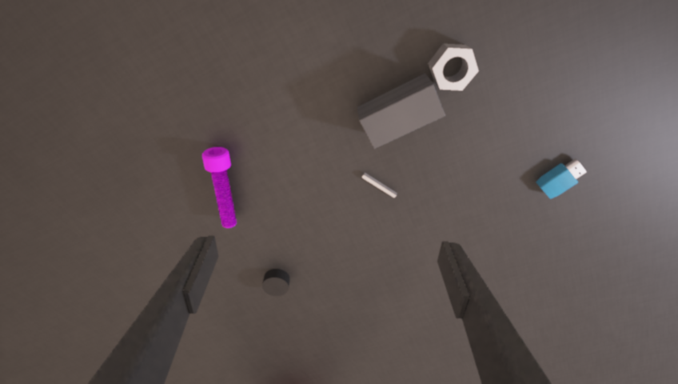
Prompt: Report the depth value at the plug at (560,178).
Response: Depth: 281 mm.

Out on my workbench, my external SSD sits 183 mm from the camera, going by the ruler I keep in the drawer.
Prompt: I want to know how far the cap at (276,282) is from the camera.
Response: 338 mm.

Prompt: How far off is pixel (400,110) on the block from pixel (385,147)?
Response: My estimate is 47 mm.

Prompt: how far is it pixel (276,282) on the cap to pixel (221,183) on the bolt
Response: Looks like 113 mm.

